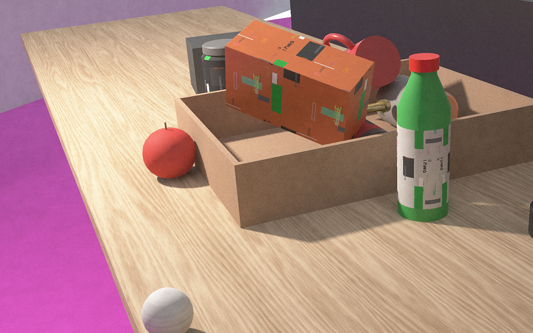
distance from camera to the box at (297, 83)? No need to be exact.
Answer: 0.78 metres
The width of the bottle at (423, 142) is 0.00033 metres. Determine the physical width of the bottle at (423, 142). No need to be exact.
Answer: Roughly 0.05 metres. The 0.00033 metres figure must have the wrong number or unit.
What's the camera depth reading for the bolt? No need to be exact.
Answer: 0.92 metres
